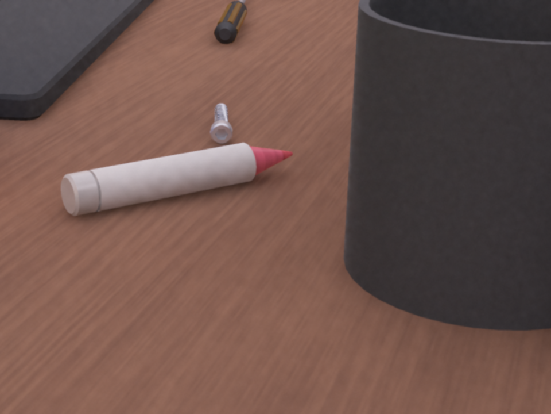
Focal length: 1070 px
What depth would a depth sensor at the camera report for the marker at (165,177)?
approximately 0.385m

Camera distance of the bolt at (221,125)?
approximately 0.45m

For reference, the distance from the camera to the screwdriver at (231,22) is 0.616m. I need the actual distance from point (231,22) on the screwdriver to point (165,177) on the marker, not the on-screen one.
approximately 0.25m

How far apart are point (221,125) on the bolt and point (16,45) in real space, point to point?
approximately 0.161m

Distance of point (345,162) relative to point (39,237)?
approximately 0.136m

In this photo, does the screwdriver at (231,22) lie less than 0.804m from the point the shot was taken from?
yes

